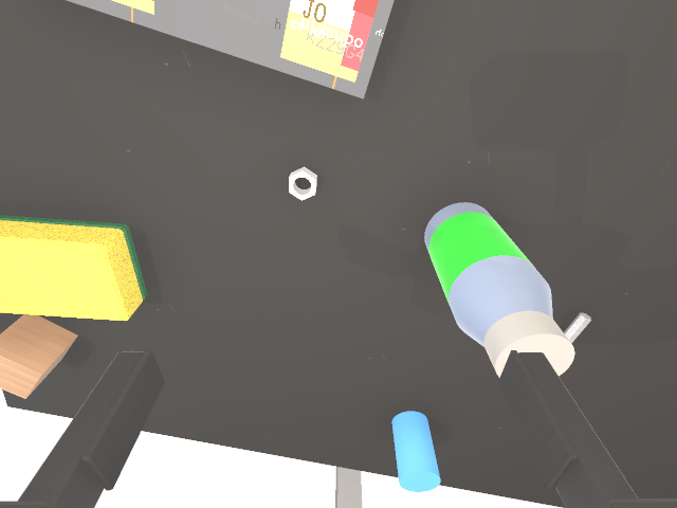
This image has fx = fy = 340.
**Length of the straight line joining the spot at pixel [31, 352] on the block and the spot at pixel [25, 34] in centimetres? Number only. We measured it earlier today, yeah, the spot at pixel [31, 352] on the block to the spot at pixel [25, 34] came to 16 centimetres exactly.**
16

